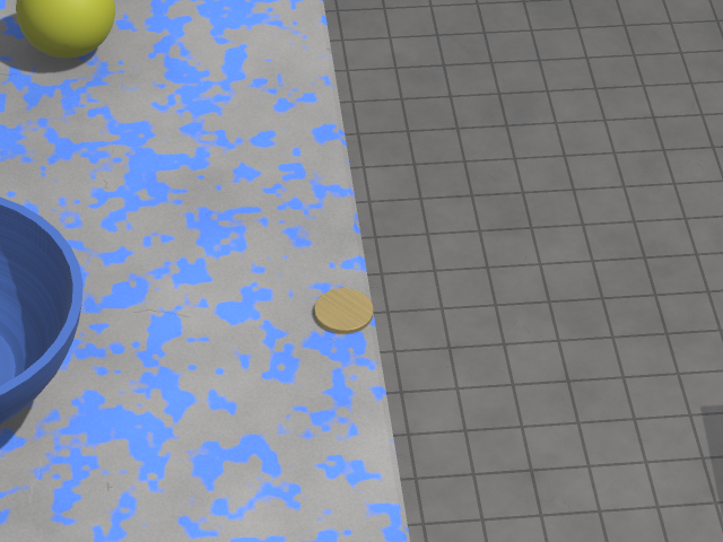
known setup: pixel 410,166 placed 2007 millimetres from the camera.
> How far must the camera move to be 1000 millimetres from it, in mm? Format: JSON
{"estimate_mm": 1007}
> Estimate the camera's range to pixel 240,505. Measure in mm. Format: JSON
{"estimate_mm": 658}
